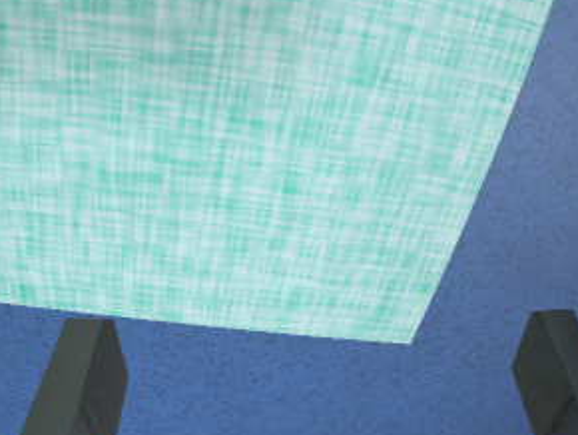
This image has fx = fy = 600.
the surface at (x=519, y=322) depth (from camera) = 282 mm
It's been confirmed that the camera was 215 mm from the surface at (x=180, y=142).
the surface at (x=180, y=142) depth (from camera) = 215 mm
